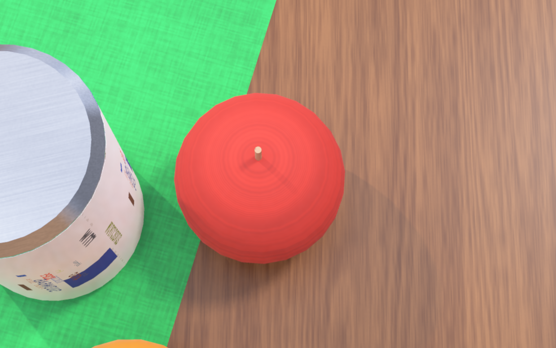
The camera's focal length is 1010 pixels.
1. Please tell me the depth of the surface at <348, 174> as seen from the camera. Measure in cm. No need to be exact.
About 44 centimetres.
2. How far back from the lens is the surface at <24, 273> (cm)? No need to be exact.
About 36 centimetres.
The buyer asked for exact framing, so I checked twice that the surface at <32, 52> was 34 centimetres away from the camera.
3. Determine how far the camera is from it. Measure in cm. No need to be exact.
34 centimetres.
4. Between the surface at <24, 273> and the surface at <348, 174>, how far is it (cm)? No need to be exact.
About 15 centimetres.
